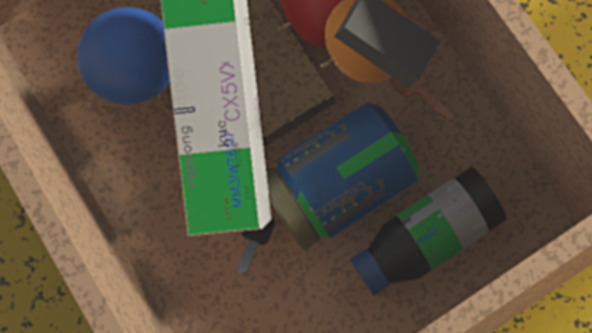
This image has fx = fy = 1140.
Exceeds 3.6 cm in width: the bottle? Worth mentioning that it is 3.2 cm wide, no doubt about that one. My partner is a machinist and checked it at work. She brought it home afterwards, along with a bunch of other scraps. No.
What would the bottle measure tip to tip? 7.8 cm.
